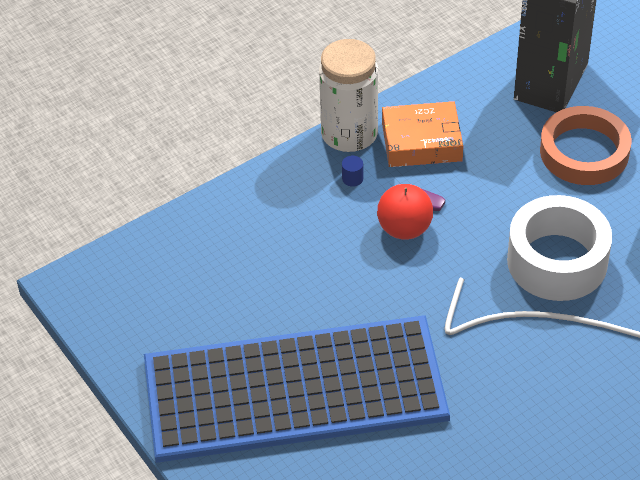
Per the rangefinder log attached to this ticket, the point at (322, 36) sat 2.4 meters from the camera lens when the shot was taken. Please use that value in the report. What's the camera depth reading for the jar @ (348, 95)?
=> 1.4 meters
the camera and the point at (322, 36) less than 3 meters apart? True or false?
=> True
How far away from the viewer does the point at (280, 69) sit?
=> 2.4 meters
